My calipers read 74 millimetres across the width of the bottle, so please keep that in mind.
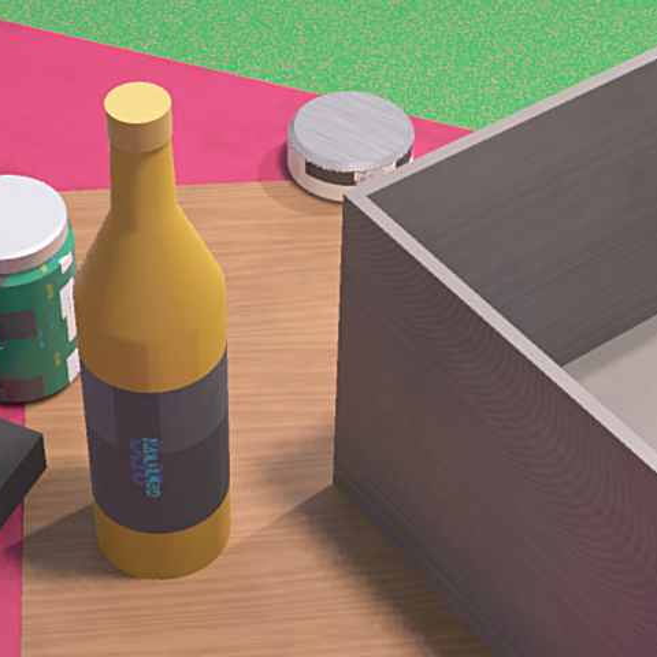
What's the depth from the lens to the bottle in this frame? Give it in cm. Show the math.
True size = 7.4 cm (as stated)
Edges: (77, 333), (226, 328)
Apparent size = √((226 - 77)² + (333 - 328)²) = 149 px
Focal length ≈ 1890 px
Distance from the camera = focal length · true size / apparent size = 1890 · 7.4 / 149 = 93.9 cm
